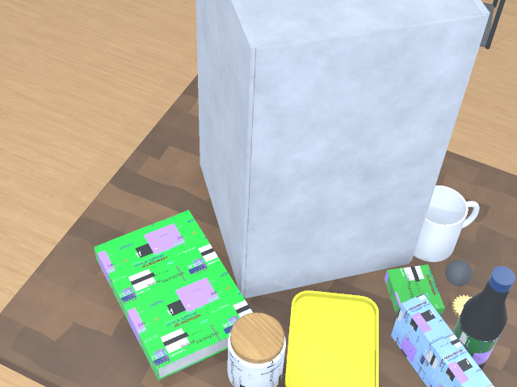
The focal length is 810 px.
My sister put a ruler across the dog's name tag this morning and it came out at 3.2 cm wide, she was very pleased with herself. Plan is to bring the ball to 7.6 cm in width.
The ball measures 4.1 cm across.
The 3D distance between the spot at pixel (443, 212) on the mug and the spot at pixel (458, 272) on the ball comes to 12.3 cm.
